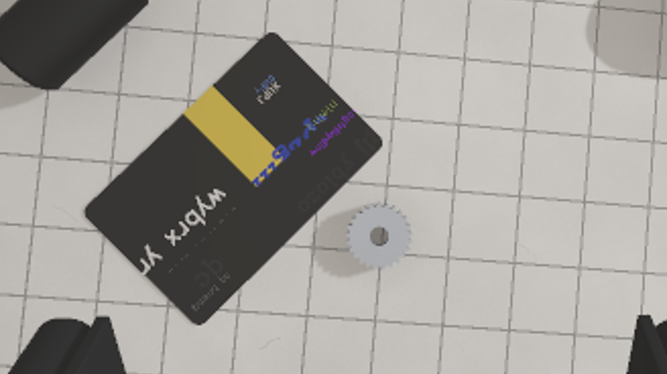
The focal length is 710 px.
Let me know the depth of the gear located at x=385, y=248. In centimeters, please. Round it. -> About 23cm
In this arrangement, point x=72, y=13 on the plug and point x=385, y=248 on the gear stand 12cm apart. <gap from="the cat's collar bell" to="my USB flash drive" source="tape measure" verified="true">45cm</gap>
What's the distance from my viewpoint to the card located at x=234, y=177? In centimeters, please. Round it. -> About 24cm
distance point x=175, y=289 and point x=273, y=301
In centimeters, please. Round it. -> About 3cm
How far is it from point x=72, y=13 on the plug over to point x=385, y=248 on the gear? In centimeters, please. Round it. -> 12cm
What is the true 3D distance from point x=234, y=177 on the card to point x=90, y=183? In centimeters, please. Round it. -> About 5cm
